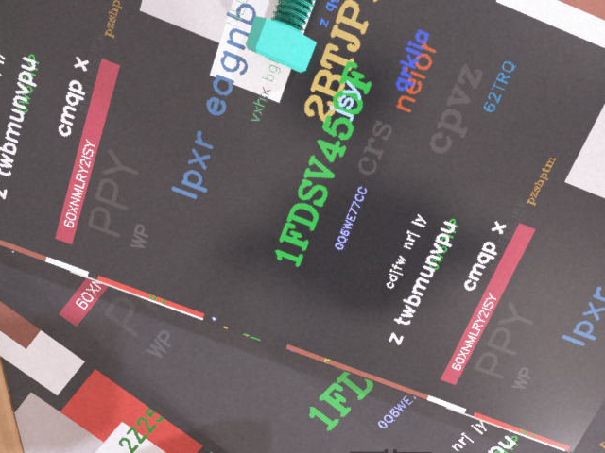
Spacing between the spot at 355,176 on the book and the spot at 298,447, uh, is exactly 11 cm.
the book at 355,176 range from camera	14 cm
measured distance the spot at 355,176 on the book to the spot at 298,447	11 cm
